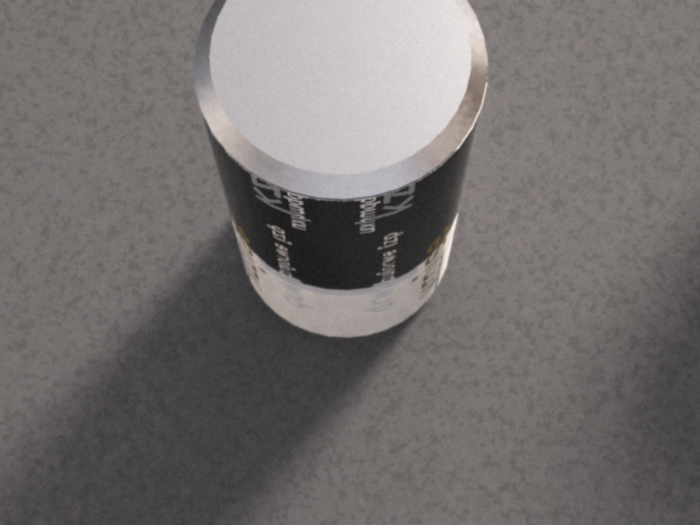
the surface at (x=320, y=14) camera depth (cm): 26.4
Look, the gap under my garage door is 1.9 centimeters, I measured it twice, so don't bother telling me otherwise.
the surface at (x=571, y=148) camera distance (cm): 38.6
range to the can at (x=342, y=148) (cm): 25.3
